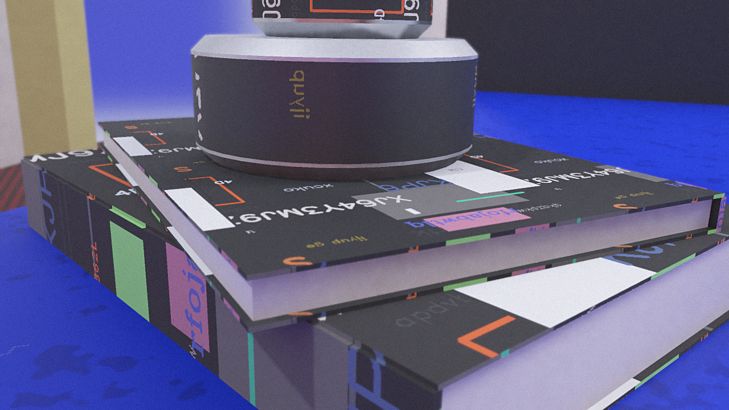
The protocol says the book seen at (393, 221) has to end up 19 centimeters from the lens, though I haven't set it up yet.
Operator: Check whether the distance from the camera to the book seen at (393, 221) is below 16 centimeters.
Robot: Yes
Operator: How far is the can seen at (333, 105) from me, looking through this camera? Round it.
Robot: Approximately 16 centimeters
